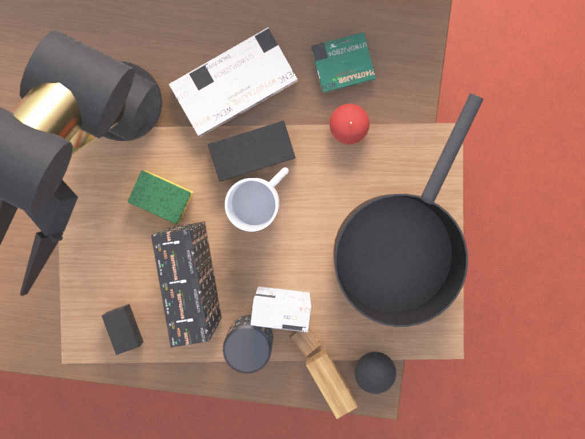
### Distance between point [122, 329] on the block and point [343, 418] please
About 0.82 m.

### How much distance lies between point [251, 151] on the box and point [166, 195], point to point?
About 0.15 m.

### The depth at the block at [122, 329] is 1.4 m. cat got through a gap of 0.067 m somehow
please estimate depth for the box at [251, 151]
About 1.39 m.

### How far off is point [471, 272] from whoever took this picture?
About 2.03 m.

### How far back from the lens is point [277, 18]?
About 1.42 m.

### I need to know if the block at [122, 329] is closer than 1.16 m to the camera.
No.

